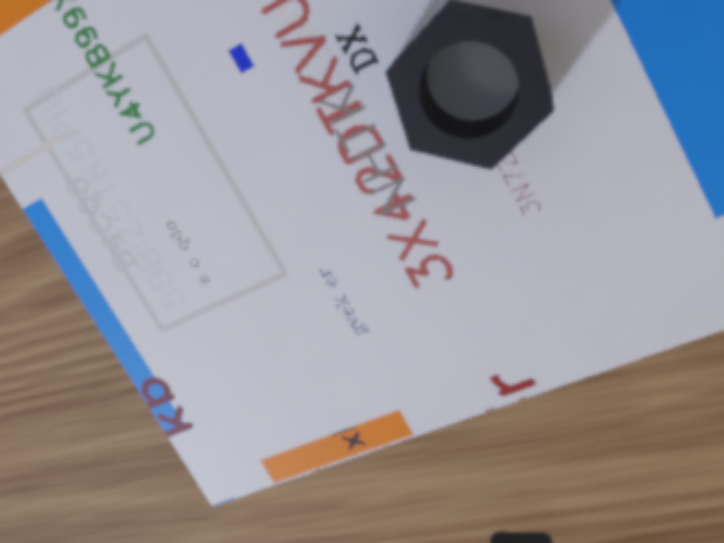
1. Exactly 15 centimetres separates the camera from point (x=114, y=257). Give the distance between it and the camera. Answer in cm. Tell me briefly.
15 centimetres.
